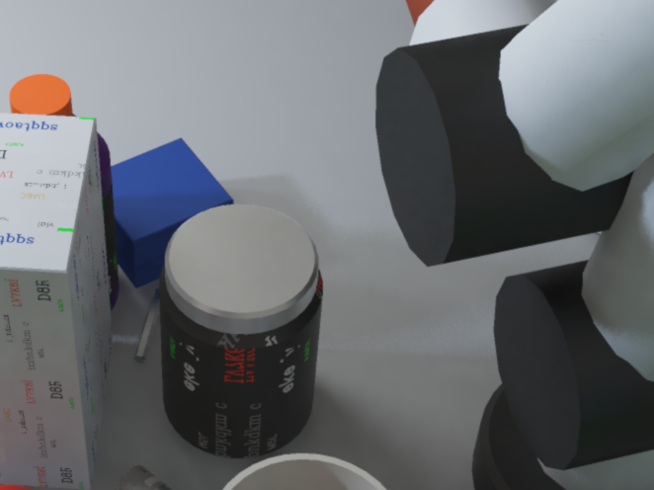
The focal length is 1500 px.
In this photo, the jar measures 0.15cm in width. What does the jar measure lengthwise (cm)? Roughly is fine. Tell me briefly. It's about 13cm long.
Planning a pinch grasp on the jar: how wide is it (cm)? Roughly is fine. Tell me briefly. About 8cm, going by the photo. Is 0.15cm a typo?
